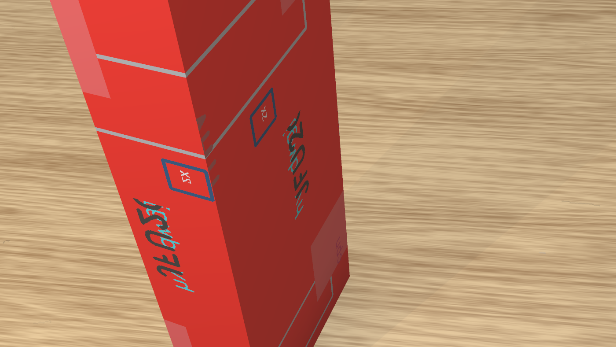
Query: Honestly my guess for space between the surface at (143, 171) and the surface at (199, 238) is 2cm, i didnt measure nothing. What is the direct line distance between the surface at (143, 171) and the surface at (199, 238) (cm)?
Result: 2.7 cm
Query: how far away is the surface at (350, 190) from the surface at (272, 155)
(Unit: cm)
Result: 16.1 cm
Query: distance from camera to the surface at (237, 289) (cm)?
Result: 24.5 cm
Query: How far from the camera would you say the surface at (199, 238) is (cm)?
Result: 23.3 cm
